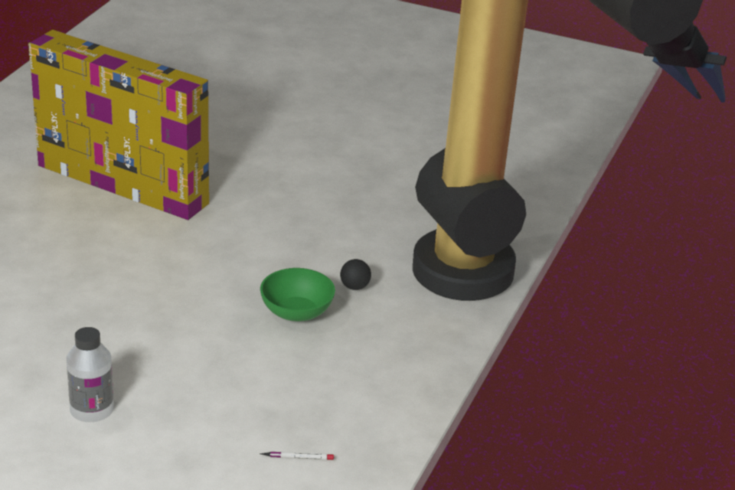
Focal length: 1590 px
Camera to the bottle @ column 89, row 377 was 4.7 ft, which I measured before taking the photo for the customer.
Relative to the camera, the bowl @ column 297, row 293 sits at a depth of 5.4 ft.
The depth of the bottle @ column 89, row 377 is 4.7 ft.
